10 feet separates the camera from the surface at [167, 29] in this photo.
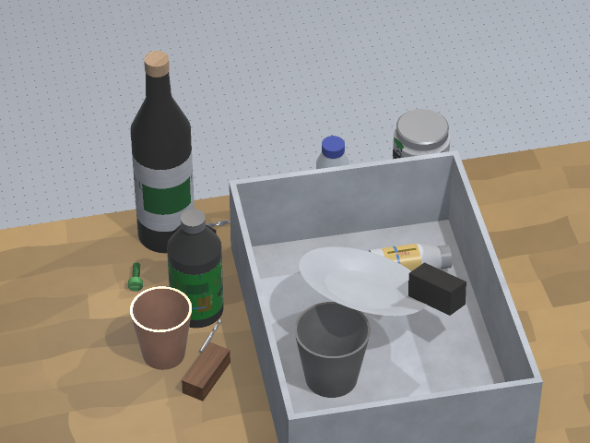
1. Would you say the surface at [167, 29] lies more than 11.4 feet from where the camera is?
no
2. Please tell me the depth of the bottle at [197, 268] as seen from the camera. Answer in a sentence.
The camera is 6 feet from the bottle at [197, 268].
